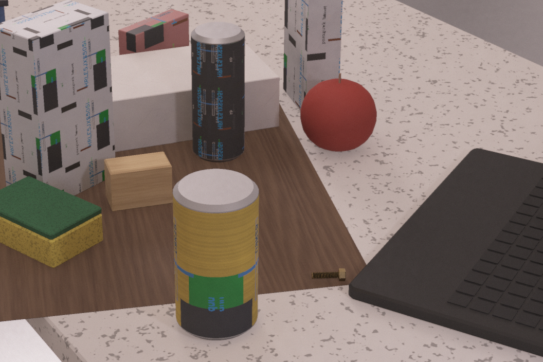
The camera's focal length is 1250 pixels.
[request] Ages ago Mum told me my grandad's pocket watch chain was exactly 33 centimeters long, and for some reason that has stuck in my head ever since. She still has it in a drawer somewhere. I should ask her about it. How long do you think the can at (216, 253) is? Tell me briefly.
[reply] About 13.4 centimeters.
